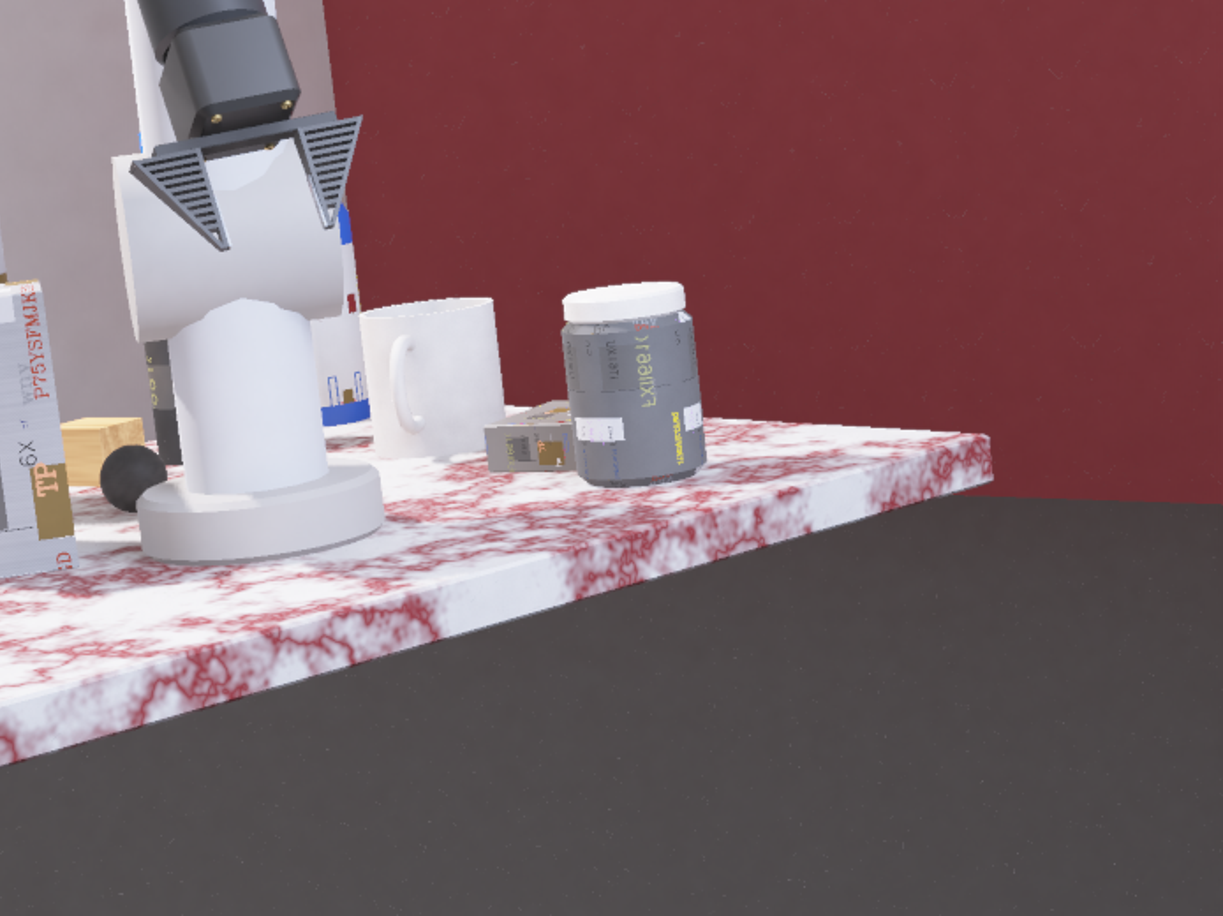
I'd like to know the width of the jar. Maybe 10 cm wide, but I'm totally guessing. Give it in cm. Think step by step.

Depth ~ 155.7 cm
Edge pixels: (568, 392), (697, 378)
Size in the image = sqrt((697 - 568)**2 + (392 - 378)**2) = 130 px
Focal length ~ 2670 px
Physical size = depth * size in the image / focal length = 155.7 * 130 / 2670 = 7.6 cm
